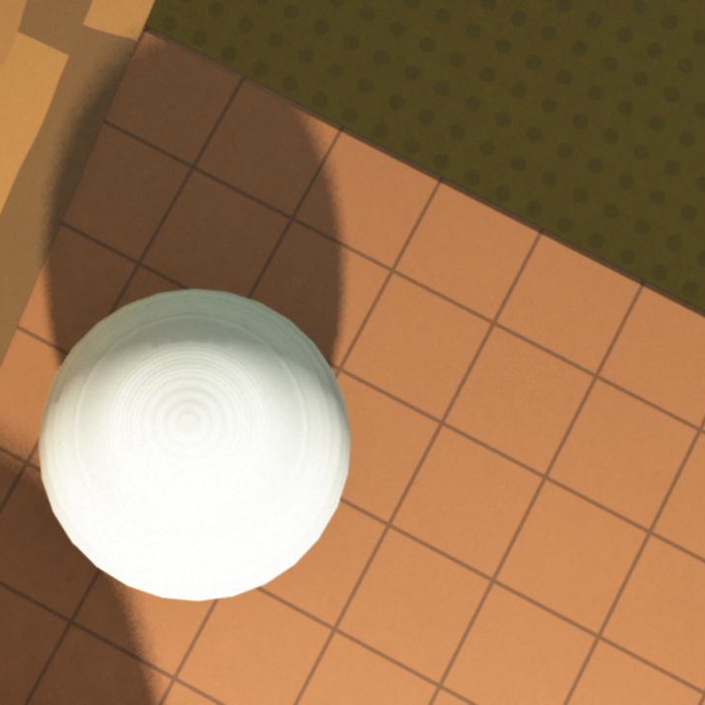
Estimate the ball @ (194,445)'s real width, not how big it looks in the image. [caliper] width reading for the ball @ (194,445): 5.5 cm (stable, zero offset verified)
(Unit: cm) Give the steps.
Physical span ≈ 5.5 cm (as stated)
There's nothing to calculate: the width is 5.5 cm.
